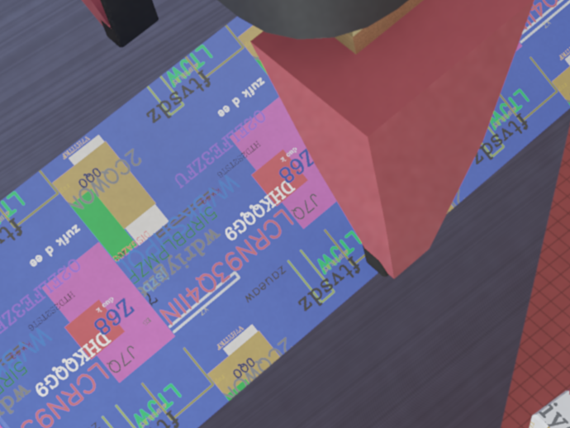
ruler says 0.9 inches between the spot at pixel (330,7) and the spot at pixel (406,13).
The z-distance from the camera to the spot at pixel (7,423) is 14.3 inches.
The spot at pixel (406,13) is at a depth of 11.6 inches.
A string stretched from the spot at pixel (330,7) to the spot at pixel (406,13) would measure 0.9 inches.
